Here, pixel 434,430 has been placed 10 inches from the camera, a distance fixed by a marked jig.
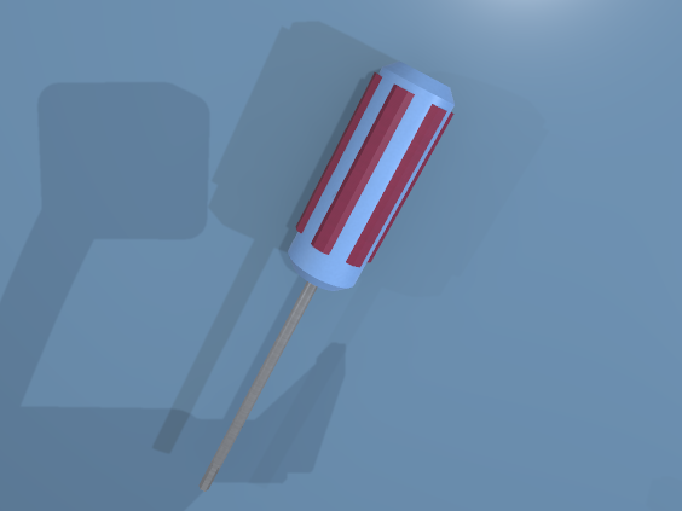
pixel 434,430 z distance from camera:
10 inches.
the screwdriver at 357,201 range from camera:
7.8 inches.
